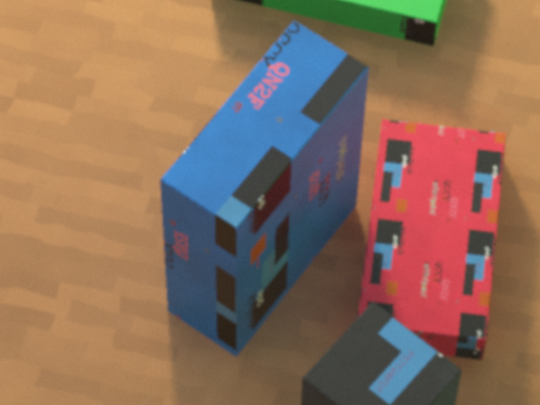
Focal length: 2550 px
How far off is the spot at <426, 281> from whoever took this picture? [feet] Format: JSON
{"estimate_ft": 6}
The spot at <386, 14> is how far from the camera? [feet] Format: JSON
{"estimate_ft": 6.4}
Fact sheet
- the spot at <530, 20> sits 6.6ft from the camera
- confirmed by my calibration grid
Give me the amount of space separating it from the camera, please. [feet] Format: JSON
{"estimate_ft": 6.6}
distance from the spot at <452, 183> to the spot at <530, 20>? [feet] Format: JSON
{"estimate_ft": 0.6}
